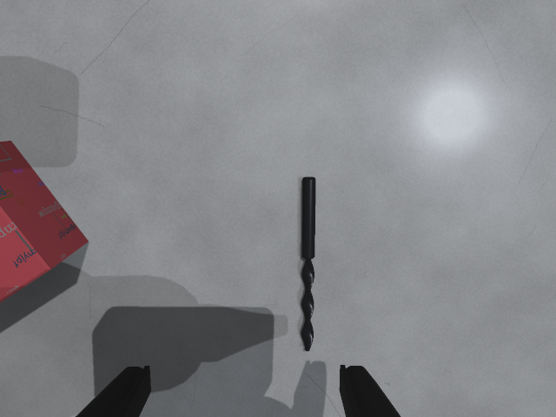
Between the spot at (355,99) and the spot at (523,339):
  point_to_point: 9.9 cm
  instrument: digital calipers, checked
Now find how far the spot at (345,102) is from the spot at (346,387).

7.9 cm.

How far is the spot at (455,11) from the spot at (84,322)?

14.7 cm.

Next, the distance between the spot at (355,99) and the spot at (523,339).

9.9 cm.

